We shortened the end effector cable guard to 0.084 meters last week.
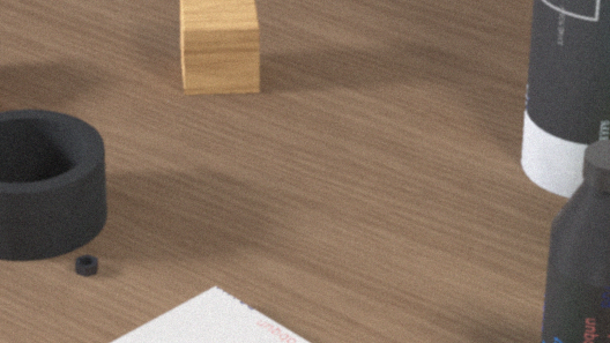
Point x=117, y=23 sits 1.584 meters from the camera.
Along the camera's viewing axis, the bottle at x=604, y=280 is 1.147 meters out.
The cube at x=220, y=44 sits 1.479 meters from the camera.
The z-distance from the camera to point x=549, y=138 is 1.383 meters.
